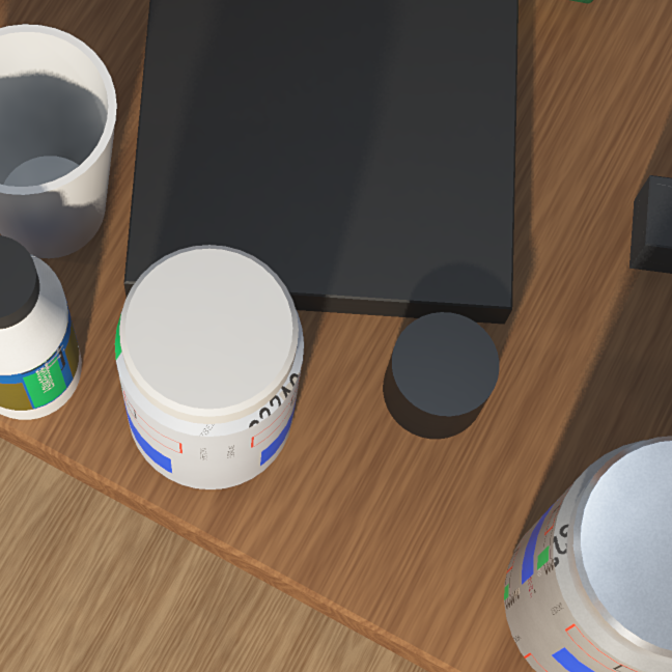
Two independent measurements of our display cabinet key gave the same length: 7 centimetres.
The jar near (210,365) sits 59 centimetres from the camera.
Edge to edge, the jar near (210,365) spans 6 centimetres.
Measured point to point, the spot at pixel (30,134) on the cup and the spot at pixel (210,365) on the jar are 17 centimetres apart.
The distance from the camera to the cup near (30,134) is 72 centimetres.
